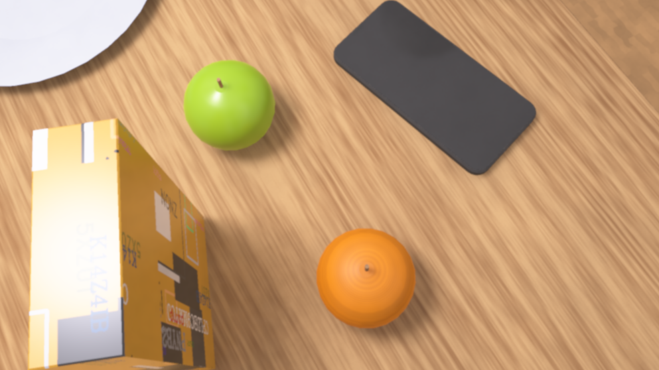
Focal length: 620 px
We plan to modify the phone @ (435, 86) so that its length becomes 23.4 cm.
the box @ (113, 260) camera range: 25.8 cm.
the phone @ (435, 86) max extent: 14.6 cm.
